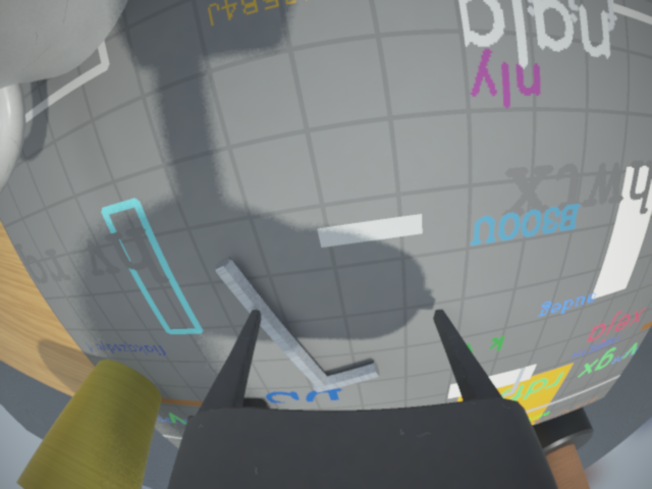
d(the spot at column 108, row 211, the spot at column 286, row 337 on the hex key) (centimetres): 9
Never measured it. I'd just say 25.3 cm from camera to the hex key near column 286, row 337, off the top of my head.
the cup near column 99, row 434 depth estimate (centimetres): 11.5
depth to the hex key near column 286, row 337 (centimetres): 12.8
